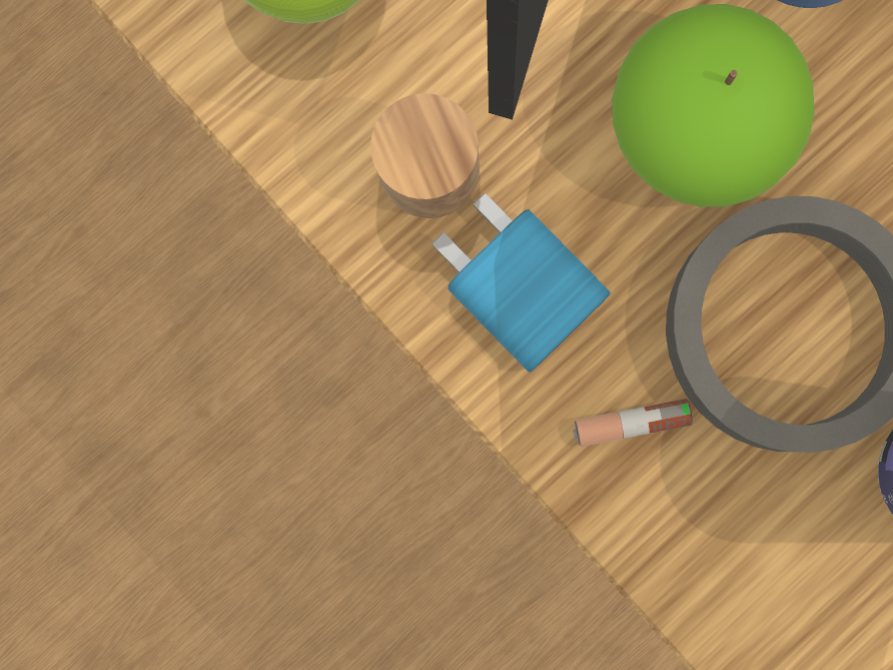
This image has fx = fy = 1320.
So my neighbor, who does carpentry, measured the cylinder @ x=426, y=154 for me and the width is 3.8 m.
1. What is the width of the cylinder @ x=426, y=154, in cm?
That 3.8 m doesn't fit this picture. I'd estimate 3.8cm.
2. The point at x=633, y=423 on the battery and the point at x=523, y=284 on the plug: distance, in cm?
6.8cm
